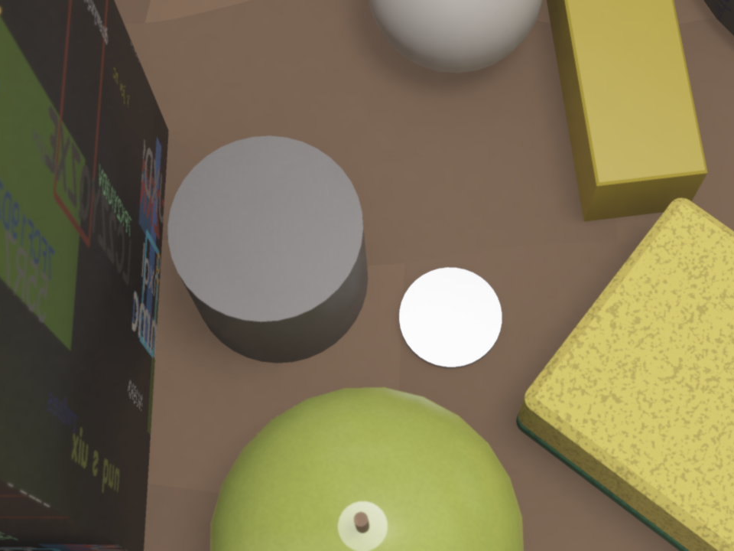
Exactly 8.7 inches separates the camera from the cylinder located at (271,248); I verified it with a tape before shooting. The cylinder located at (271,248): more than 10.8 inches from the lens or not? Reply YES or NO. NO.
